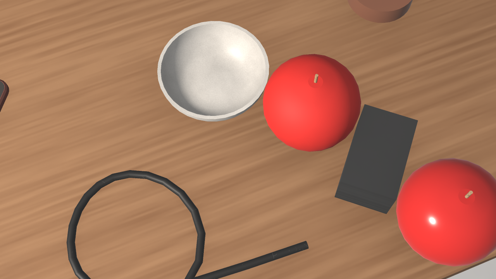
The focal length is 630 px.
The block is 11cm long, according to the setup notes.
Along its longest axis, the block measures 11cm.
